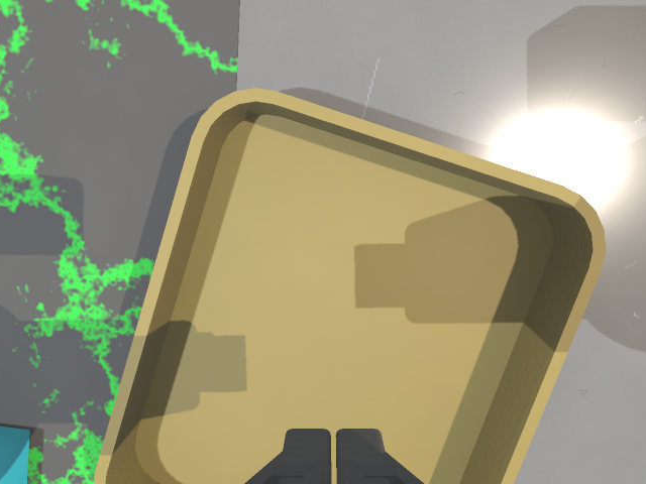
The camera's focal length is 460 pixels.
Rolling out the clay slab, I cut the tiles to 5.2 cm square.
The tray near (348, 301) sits 20.1 cm from the camera.
